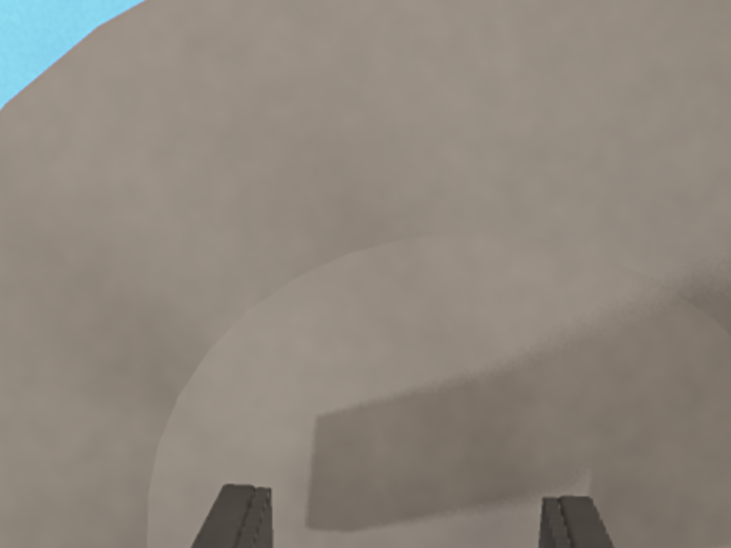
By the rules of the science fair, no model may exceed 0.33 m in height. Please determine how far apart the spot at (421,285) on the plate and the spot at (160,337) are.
0.035 m.
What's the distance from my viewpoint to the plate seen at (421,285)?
0.099 m.
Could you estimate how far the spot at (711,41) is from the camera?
0.078 m.
